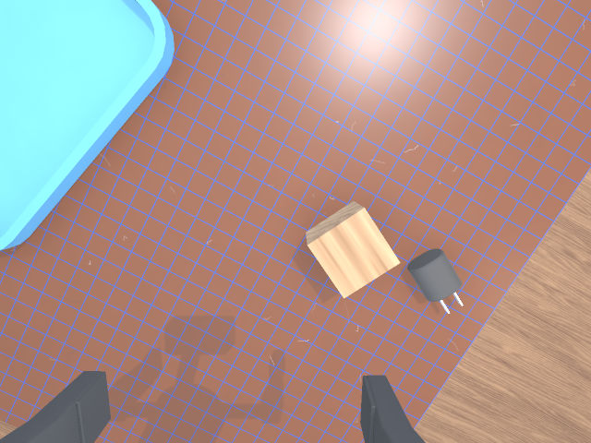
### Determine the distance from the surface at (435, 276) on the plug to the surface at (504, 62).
About 17.9cm

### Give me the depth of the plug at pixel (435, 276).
About 27.7cm

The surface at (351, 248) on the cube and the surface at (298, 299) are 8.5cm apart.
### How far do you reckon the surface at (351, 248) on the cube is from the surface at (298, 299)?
8.5cm

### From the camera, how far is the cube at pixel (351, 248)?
About 25cm

